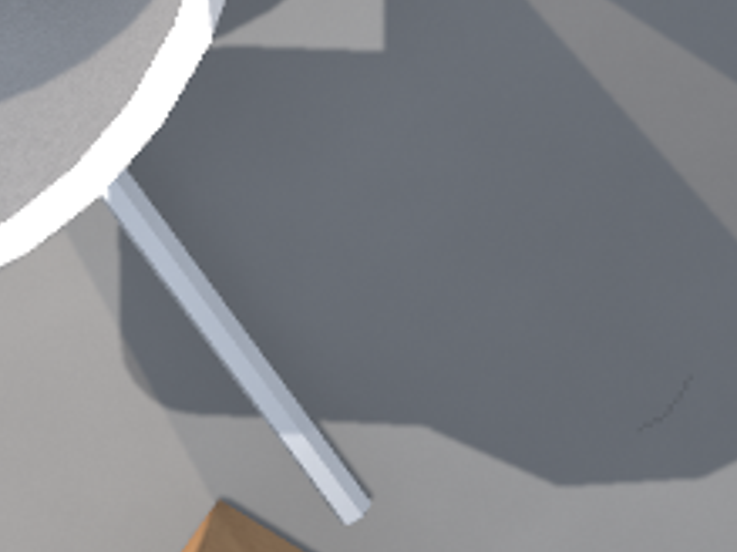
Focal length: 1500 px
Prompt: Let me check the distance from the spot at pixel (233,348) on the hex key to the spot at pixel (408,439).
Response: 0.032m.

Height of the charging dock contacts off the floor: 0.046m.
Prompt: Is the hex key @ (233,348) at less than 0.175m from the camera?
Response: No.

